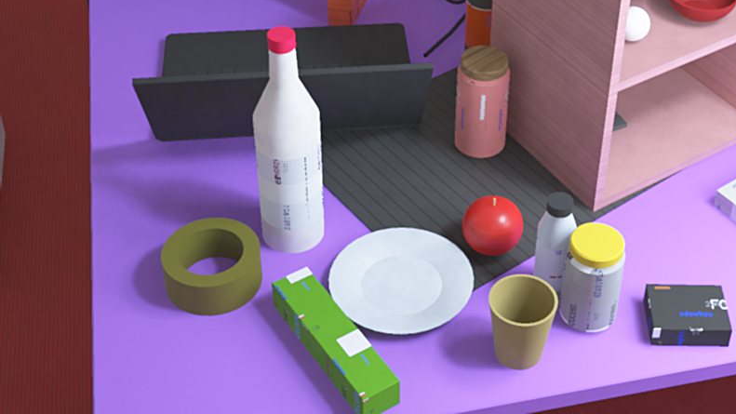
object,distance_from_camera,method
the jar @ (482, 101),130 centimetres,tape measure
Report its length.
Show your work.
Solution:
Depth = 130.0 cm, as given
Edges: (477, 157), (485, 46)
Span in pixels = √((485 - 477)² + (157 - 46)²) = 111 px
Focal length ≈ 1230 px
True span = depth × span in pixels / focal length = 130.0 × 111 / 1230 = 11.7 cm
